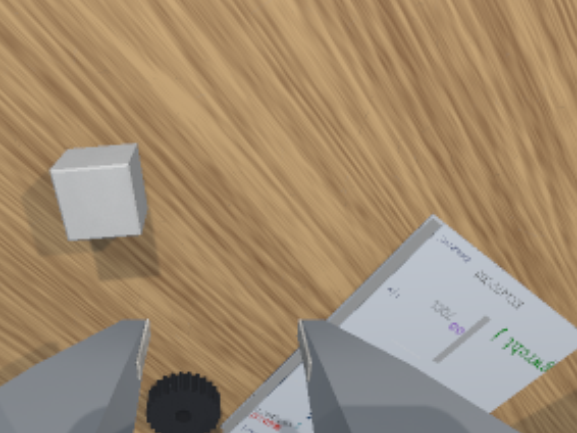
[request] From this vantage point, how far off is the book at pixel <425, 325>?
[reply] 32.3cm.
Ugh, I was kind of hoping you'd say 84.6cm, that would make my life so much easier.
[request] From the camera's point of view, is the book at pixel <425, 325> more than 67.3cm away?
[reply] No.
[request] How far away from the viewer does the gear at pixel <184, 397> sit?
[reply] 31.4cm.
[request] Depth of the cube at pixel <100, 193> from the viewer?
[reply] 22.5cm.
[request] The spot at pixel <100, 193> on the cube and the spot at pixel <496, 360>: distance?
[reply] 29cm.
